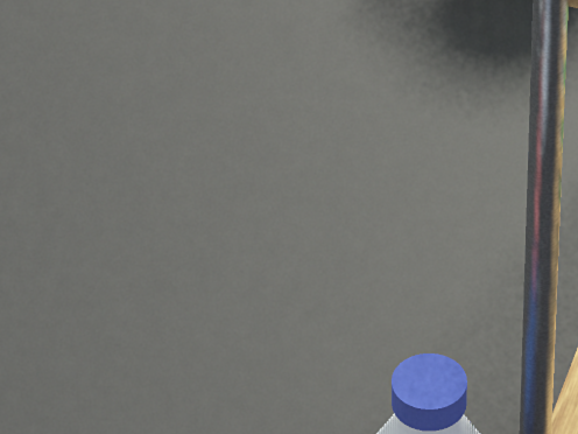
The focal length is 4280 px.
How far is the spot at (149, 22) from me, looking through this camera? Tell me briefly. I'd estimate 2.2 metres.
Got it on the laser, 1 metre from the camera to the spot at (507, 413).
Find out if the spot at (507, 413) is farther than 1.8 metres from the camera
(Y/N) N
